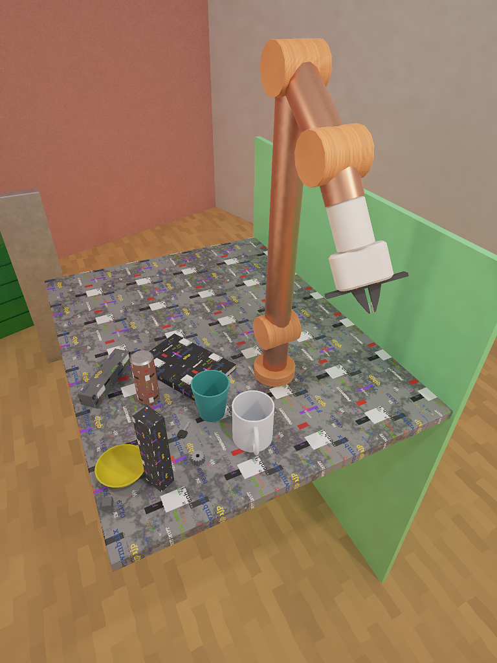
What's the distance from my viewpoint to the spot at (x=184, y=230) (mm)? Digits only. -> 4012
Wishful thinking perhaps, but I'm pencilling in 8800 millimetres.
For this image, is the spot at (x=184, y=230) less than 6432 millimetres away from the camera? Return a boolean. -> true
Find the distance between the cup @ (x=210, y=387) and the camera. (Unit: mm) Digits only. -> 1036
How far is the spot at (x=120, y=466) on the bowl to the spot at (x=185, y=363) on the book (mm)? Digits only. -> 327
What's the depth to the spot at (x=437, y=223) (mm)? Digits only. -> 2834
